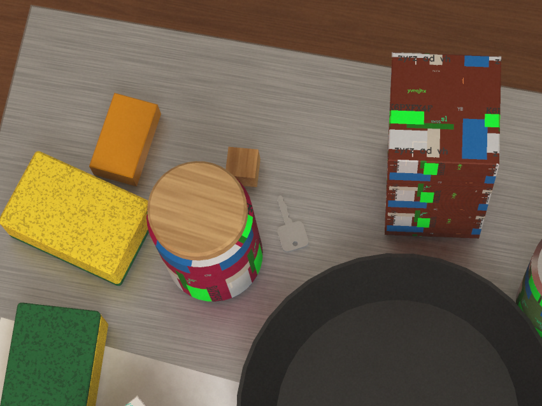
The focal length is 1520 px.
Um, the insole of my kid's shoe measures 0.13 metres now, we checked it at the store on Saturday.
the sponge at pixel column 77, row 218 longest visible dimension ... 0.105 metres
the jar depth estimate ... 1.058 metres
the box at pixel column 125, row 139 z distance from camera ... 1.191 metres
